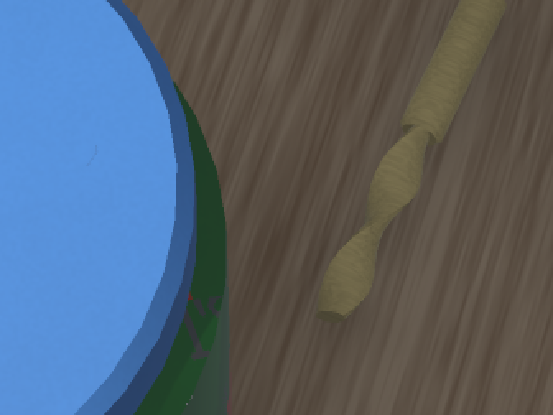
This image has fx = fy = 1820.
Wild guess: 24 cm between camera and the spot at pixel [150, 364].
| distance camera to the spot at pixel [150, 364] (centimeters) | 20.7 |
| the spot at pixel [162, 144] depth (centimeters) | 21.1 |
